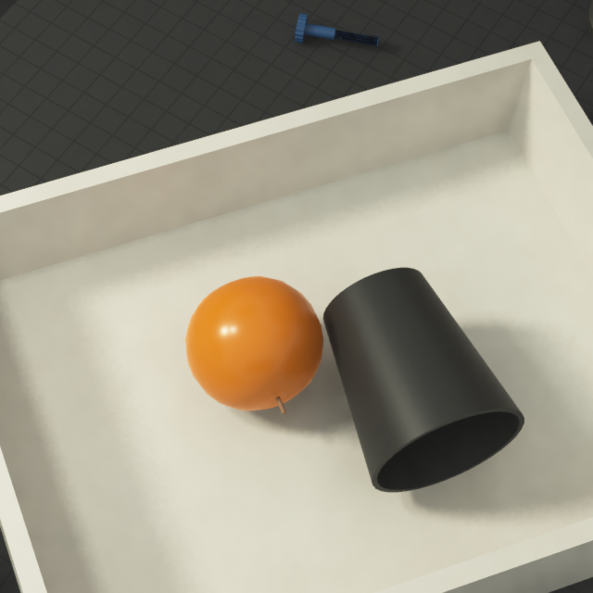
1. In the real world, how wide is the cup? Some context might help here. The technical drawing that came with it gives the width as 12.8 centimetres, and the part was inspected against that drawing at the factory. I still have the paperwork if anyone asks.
12.8 centimetres wide.
